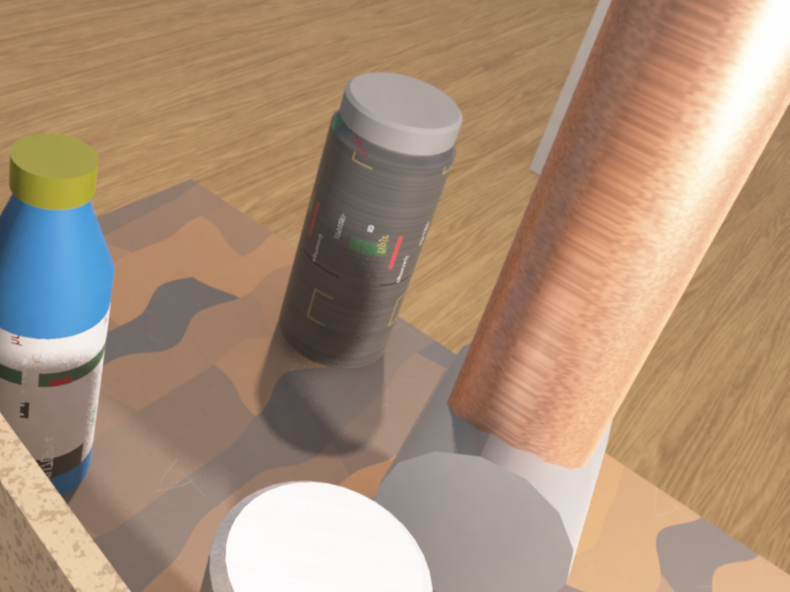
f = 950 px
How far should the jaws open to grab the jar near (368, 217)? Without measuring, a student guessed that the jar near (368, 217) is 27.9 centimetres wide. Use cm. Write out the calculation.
Distance ≈ 48.0 cm
Opposite edges: (309, 202), (424, 240)
Span in pixels = √((424 - 309)² + (240 - 202)²) = 121 px
Physical span = distance · span in pixels / focal length = 48.0 · 121 / 950 = 6.1 cm
